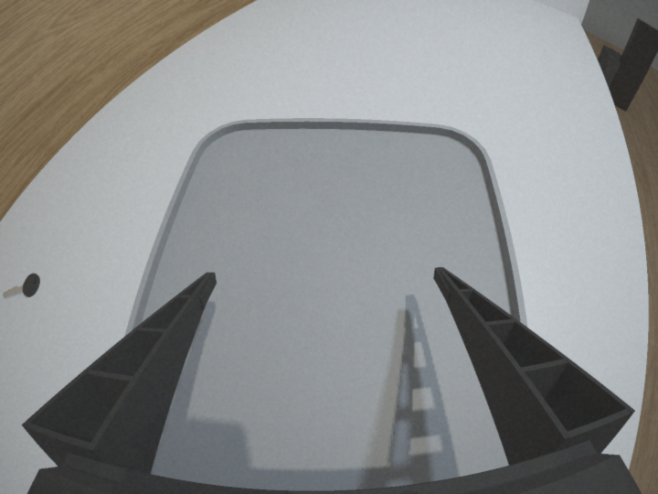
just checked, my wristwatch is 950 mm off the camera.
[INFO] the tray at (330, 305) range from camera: 183 mm
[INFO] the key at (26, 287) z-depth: 194 mm
